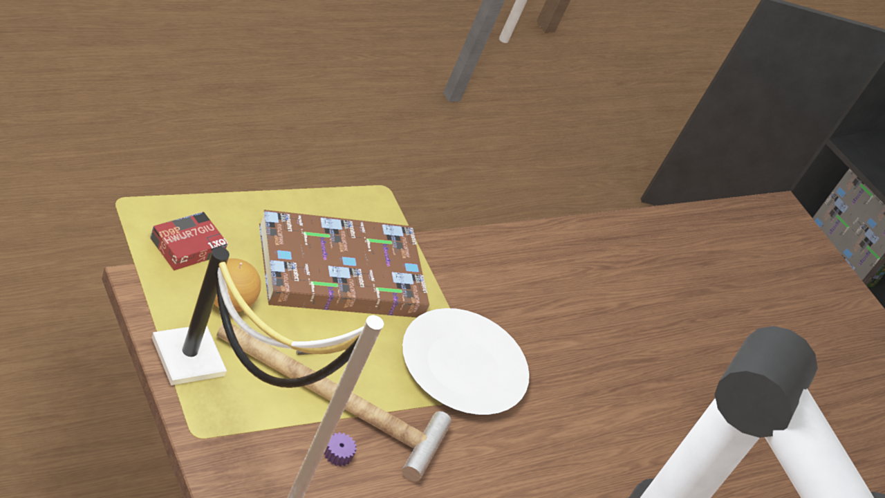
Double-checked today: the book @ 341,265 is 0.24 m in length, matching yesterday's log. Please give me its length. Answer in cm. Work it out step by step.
True size = 24.0 cm (from the question)
So the length is 24.0 cm.
